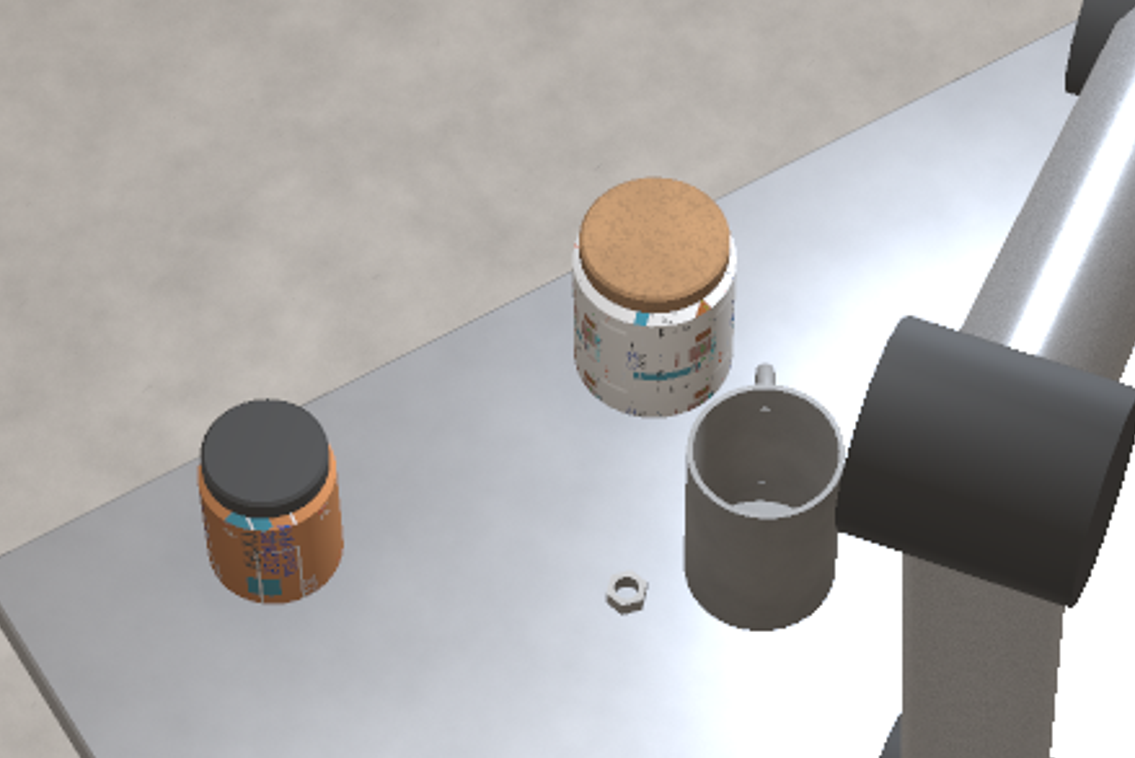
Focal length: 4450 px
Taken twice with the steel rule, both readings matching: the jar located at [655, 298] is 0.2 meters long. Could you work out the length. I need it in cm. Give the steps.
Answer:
True size ≈ 20.0 cm (your figure)
No estimate is needed, so the answer is 20.0 cm.
